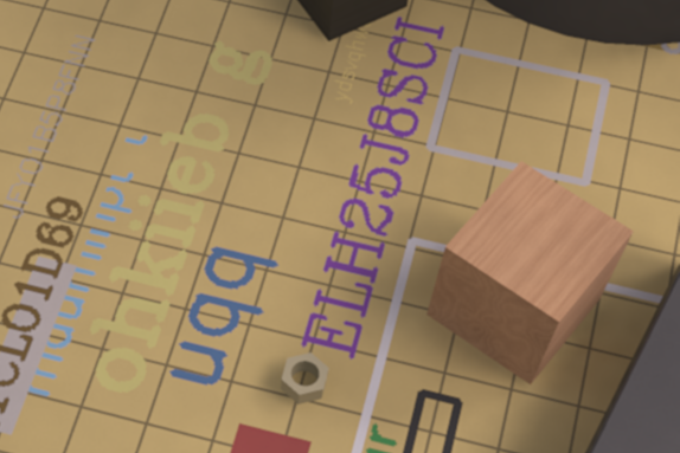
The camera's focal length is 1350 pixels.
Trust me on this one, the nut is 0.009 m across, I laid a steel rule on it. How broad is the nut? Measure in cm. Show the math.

Actual size: about 0.9 cm (from the question)
There's nothing to calculate: the width is 0.9 cm.
